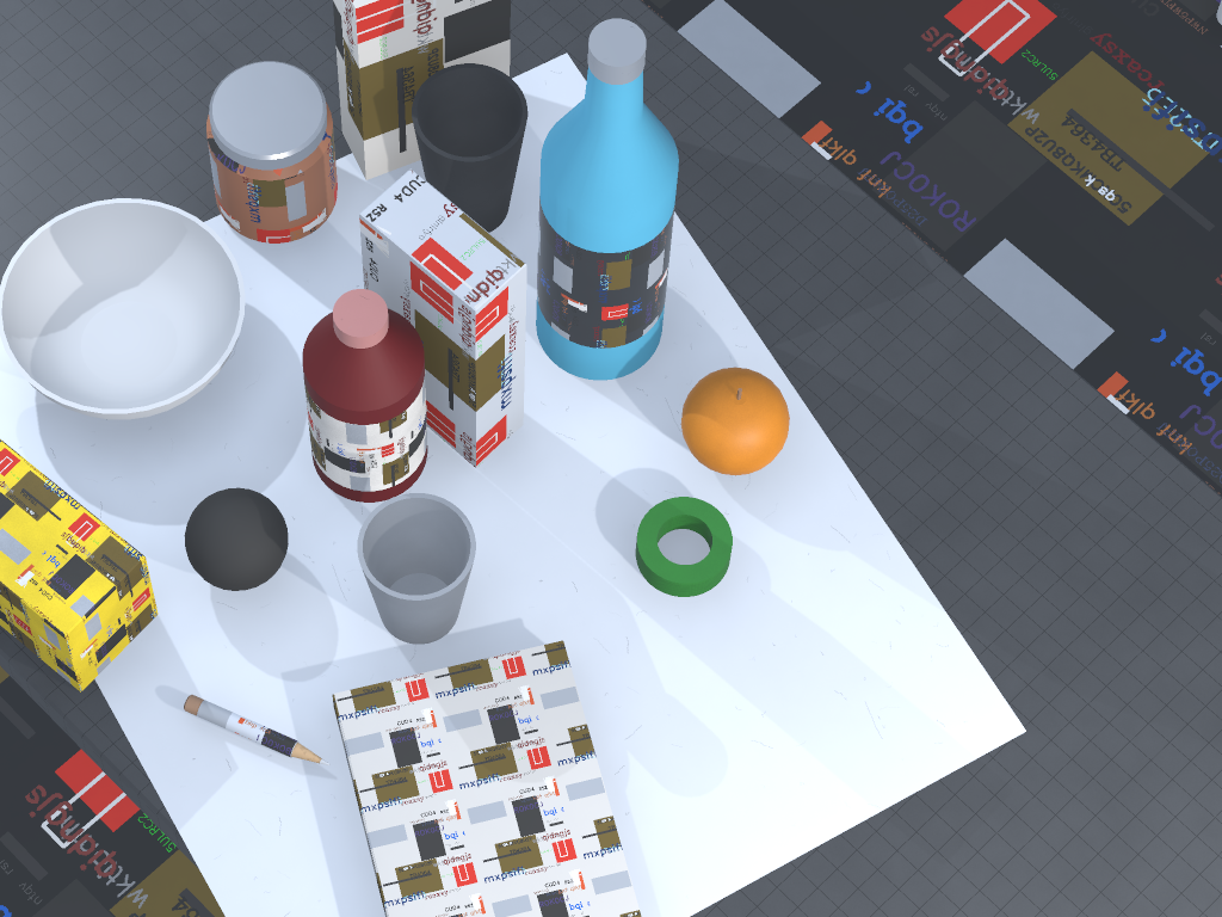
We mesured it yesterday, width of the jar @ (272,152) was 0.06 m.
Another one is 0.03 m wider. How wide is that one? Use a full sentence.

That comes to 0.09 m.

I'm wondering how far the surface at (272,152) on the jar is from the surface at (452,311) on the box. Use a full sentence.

The direct distance between the surface at (452,311) on the box and the surface at (272,152) on the jar works out to 0.16 m.

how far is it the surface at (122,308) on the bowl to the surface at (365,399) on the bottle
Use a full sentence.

A string stretched from the surface at (122,308) on the bowl to the surface at (365,399) on the bottle would measure 0.19 m.

